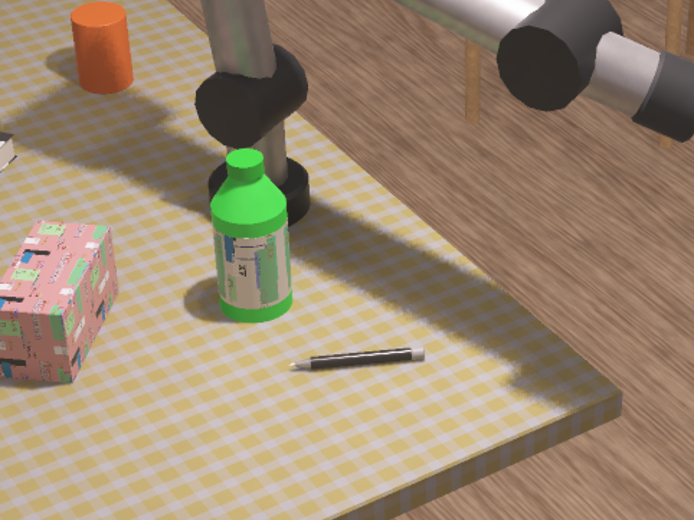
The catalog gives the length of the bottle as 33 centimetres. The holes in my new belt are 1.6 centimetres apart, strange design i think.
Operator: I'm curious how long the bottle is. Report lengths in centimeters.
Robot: 33
